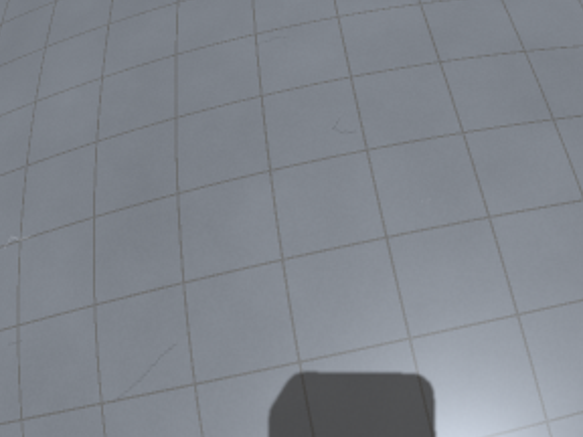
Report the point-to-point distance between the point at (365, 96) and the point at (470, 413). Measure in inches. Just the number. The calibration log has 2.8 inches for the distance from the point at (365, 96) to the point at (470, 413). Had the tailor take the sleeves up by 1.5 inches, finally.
2.8
